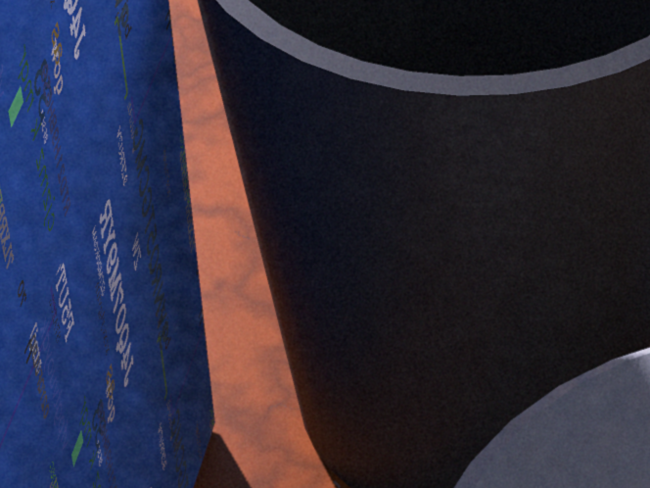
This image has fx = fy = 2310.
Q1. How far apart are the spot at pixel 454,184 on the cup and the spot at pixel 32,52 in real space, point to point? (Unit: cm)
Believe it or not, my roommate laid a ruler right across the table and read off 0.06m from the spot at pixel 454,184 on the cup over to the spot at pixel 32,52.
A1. From the spot at pixel 454,184 on the cup to the spot at pixel 32,52 it is 6 cm.

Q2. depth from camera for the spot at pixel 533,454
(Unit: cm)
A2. Along the camera's viewing axis, the spot at pixel 533,454 is 19 cm out.

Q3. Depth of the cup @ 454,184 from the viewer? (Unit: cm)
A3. The cup @ 454,184 is at a depth of 28.5 cm.

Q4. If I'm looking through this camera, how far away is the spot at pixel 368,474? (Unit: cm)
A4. The z-distance from the camera to the spot at pixel 368,474 is 34.8 cm.

